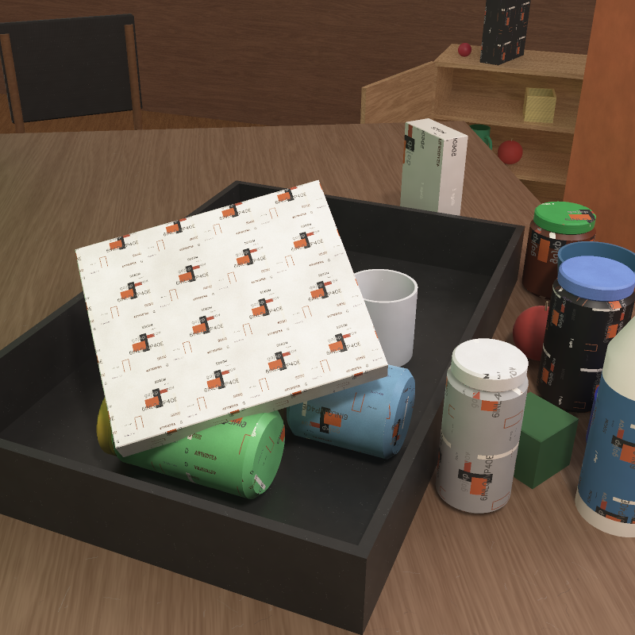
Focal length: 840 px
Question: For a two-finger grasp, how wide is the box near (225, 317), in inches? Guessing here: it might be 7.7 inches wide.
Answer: I'd put it at 8.9 inches.

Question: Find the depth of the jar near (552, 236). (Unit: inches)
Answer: Close to 39.1 inches.

